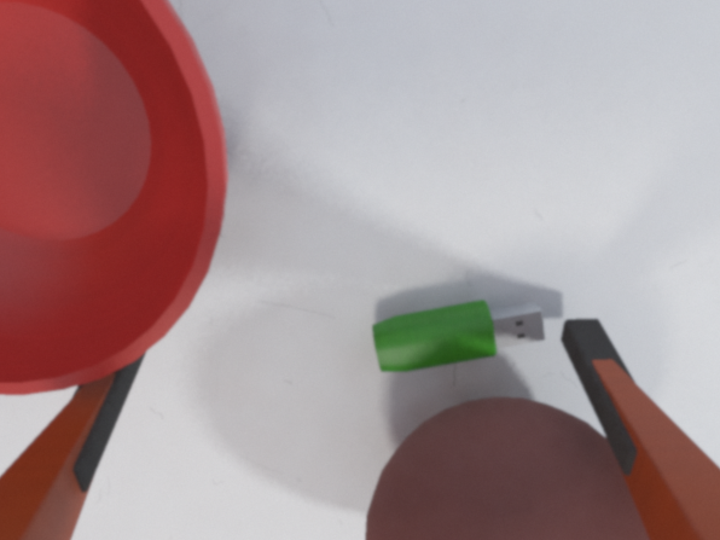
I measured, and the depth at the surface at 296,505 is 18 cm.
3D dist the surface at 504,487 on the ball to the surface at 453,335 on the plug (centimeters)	3.9
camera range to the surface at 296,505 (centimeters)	18
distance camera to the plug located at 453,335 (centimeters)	14.4
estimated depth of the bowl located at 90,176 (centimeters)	13.7
